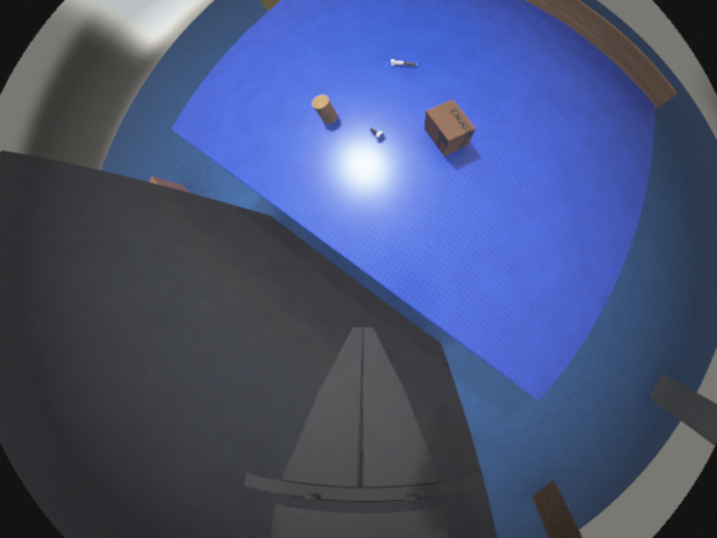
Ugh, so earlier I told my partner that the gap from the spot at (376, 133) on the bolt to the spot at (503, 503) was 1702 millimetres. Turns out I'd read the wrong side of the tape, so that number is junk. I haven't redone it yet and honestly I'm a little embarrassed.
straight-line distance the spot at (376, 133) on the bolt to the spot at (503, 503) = 2800 millimetres
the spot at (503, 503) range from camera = 1221 millimetres
